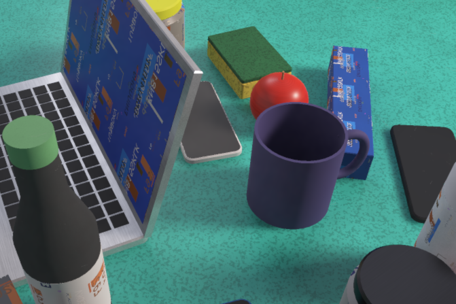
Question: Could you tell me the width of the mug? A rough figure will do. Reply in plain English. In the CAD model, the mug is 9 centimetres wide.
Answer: The answer is 9 centimetres.

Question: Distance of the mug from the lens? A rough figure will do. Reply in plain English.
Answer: 50 centimetres.

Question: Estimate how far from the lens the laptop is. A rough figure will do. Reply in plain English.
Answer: The camera is 61 centimetres from the laptop.

